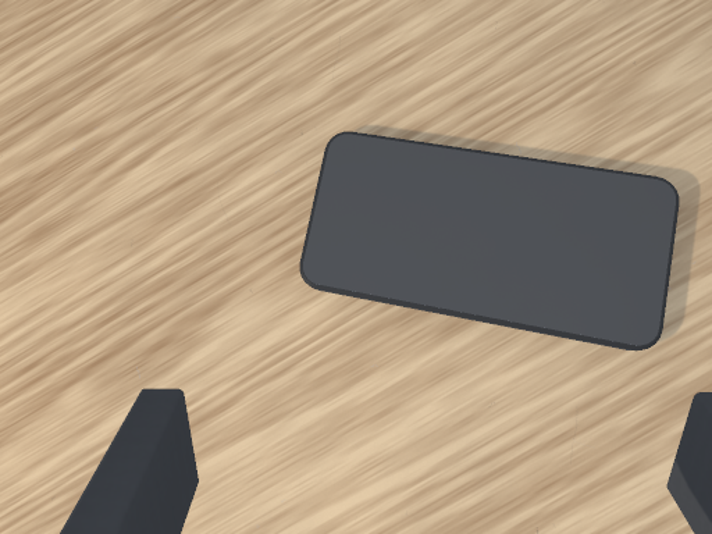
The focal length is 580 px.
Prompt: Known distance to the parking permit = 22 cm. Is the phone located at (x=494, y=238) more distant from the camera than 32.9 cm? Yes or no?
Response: No.

